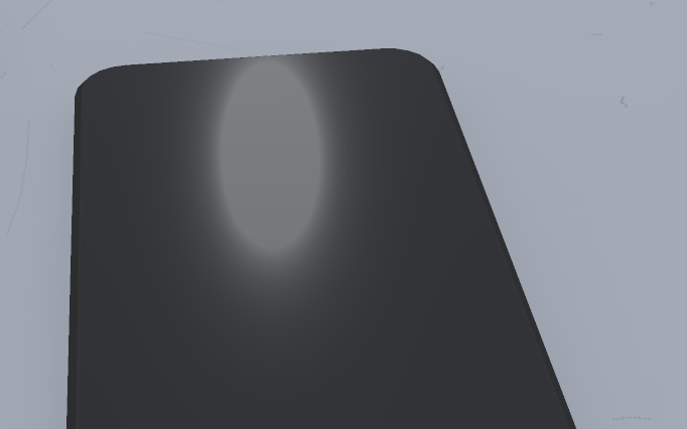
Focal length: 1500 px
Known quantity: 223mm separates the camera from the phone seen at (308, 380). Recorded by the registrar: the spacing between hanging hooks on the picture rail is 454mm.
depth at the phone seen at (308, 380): 223mm
